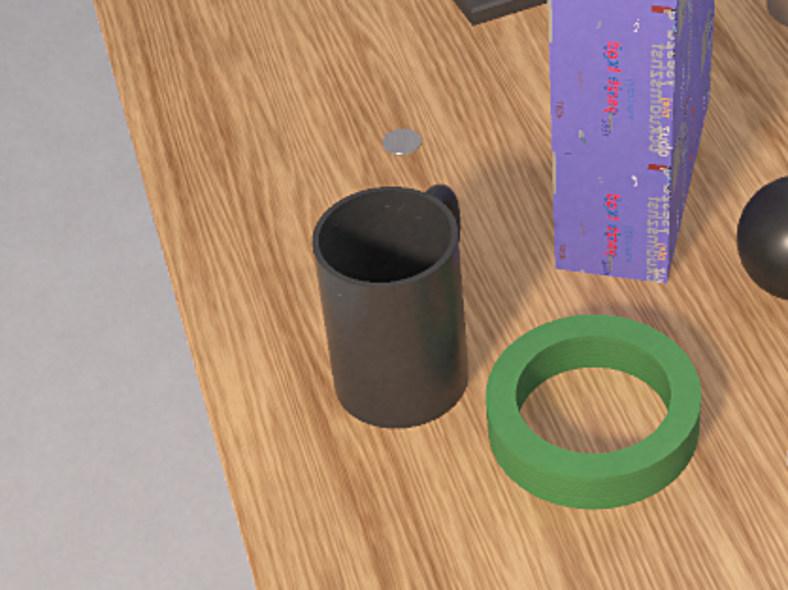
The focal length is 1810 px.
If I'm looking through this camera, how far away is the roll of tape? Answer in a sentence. Its depth is about 84.8 cm.
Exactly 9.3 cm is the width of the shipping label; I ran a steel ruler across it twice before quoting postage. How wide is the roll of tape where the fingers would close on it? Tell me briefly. The roll of tape: about 10.3 cm.
